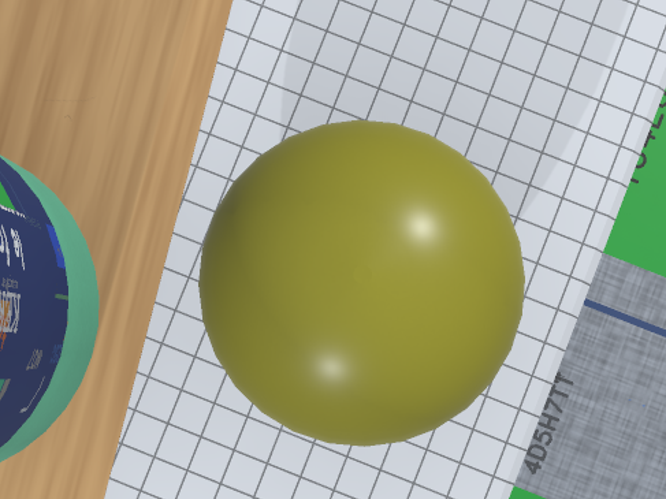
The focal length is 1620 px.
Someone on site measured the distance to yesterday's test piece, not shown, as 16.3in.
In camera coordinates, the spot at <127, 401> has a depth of 14.4in.
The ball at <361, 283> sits 11.8in from the camera.
